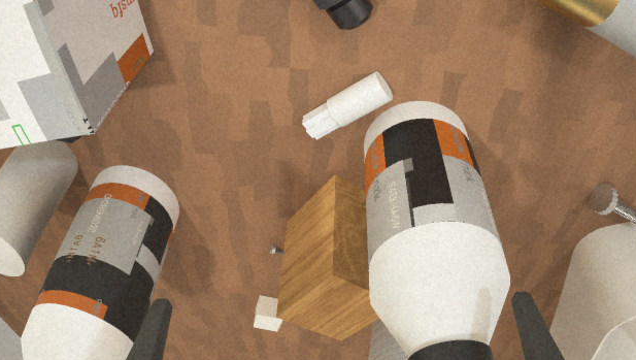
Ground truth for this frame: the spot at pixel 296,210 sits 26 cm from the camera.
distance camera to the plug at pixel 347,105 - 19 cm.
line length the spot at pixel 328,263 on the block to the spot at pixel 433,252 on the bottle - 7 cm.
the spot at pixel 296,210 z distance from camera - 26 cm.
